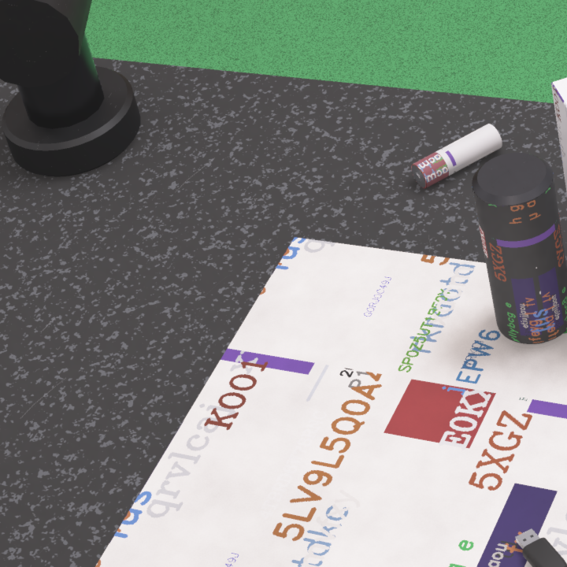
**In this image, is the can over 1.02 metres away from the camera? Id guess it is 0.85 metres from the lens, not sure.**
yes

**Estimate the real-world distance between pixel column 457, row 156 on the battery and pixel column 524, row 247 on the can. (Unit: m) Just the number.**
0.22

